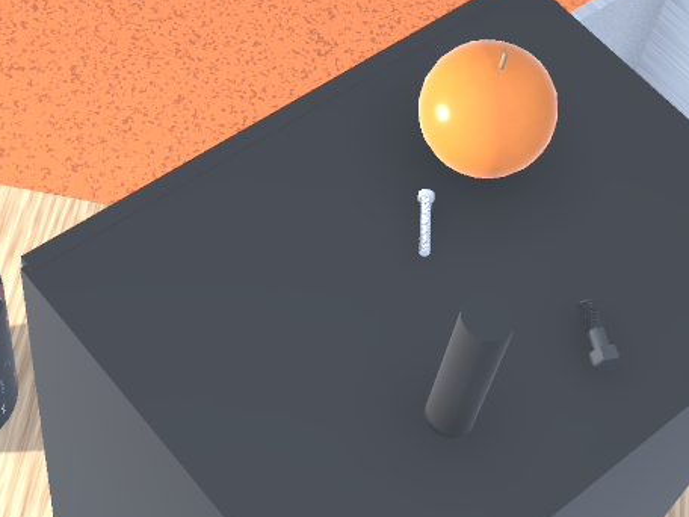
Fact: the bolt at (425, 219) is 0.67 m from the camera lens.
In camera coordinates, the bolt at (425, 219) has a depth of 0.67 m.
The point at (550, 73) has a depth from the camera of 0.738 m.
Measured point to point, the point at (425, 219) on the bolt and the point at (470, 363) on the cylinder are 0.125 m apart.
